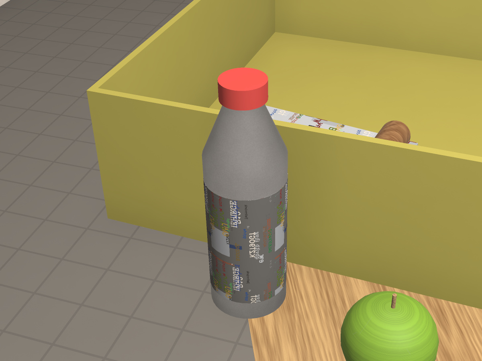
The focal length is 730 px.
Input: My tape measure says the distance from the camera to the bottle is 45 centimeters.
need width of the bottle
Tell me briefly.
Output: 5.3 centimeters wide.
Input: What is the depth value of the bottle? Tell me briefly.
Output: According to the information above, 45 centimeters.
